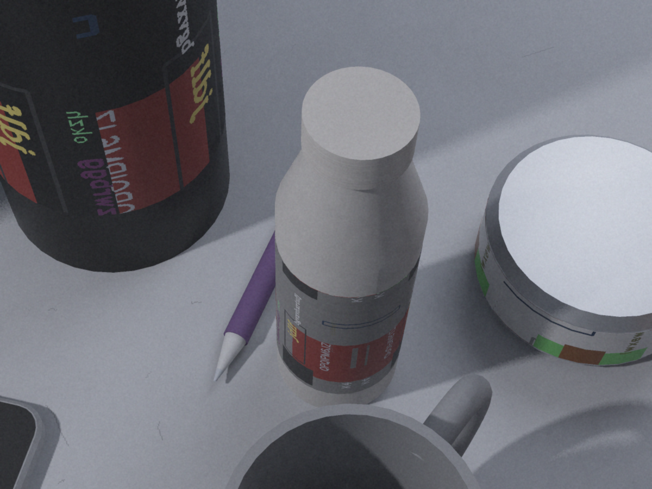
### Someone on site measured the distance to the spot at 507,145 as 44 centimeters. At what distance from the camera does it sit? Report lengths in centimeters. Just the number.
44

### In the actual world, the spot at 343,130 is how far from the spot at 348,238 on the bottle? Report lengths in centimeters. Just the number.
3.4

